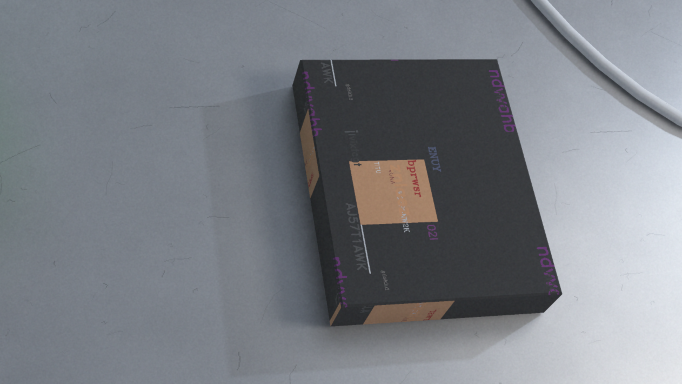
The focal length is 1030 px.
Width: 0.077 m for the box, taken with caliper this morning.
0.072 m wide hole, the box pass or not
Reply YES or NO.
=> NO
